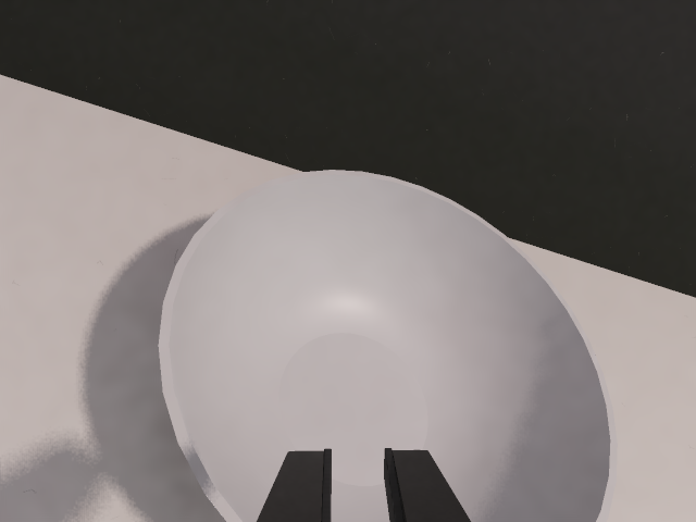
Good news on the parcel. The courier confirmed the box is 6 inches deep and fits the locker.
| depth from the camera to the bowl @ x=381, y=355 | 9.9 inches |
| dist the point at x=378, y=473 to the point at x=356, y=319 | 2.8 inches |
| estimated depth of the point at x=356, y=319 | 10.1 inches |
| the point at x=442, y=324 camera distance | 10.2 inches |
